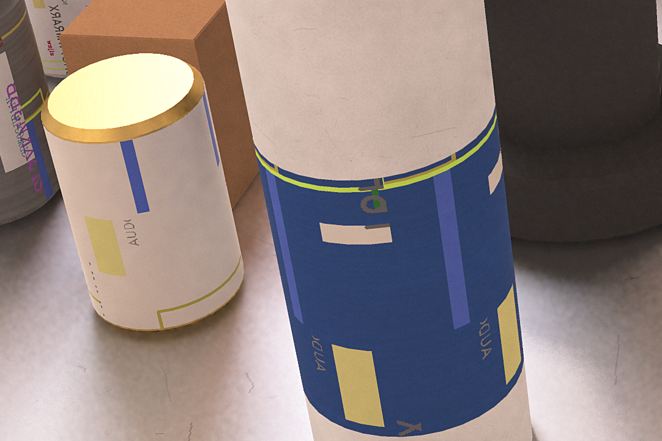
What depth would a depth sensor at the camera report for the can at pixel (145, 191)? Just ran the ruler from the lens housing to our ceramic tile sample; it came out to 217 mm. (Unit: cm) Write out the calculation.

True span ≈ 12.7 cm
Endpoints: (111, 58), (183, 327)
Apparent span = √((183 − 111)² + (327 − 58)²) = 278 px
Focal length ≈ 1780 px
Distance = focal length × true span ÷ apparent span = 1780 × 12.7 ÷ 278 = 81.3 cm
